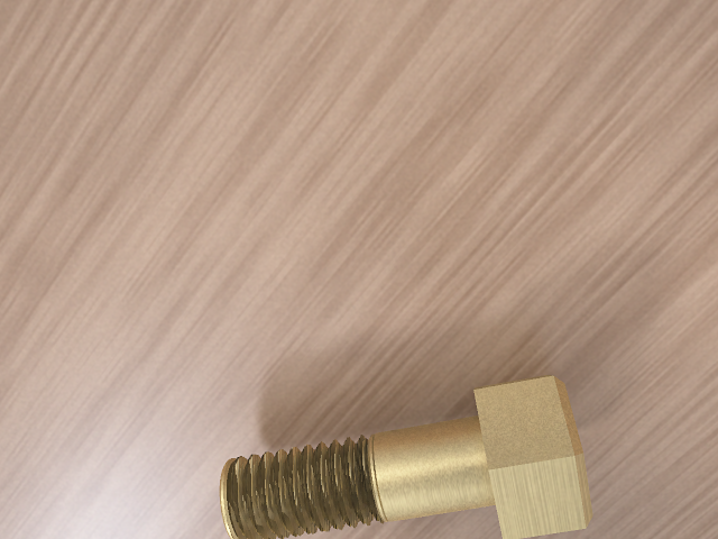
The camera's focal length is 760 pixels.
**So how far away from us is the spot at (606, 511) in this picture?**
About 15.2 cm.

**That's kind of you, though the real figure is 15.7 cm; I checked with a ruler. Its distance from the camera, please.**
15.7 cm.

